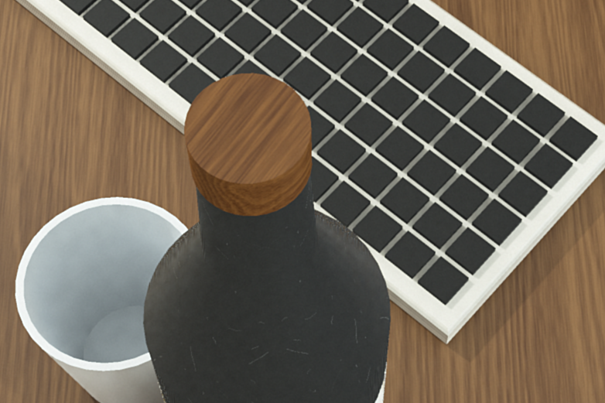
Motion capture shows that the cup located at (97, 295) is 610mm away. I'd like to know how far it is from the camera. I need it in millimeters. 610mm
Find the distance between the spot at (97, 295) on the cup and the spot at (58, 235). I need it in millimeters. 54mm
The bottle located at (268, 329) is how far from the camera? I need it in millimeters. 390mm
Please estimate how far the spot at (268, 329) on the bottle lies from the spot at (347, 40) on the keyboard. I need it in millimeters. 305mm
